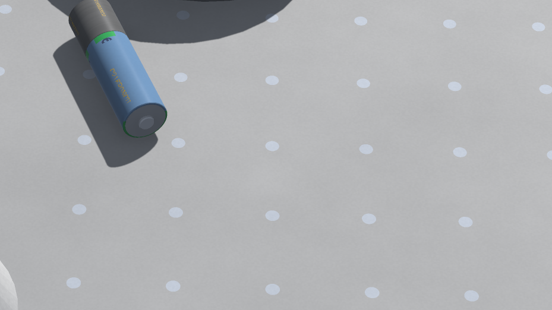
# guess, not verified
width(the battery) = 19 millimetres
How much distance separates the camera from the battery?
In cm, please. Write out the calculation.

Actual size ≈ 1.4 cm
Edge pixels: (97, 77), (138, 56)
Size in pixels = √((138 - 97)² + (77 - 56)²) = 46 px
Focal length ≈ 2420 px
Depth = focal length × actual size / size in pixels = 2420 × 1.4 / 46 = 73.7 cm
